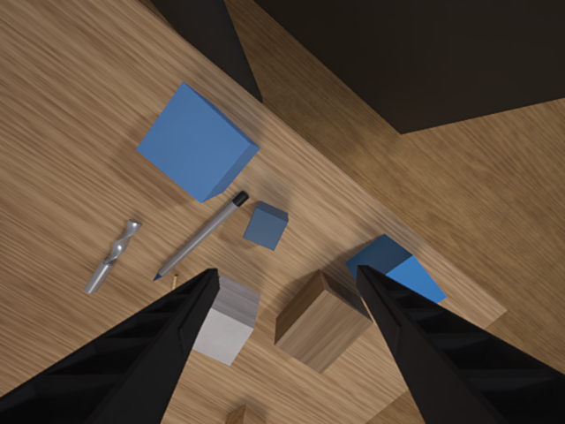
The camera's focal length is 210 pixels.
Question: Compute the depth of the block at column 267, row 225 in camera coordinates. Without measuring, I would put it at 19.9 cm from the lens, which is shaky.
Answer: 17.4 cm

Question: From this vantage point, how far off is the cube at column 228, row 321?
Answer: 17.7 cm

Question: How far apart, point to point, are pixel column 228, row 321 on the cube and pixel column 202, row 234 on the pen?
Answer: 8.2 cm

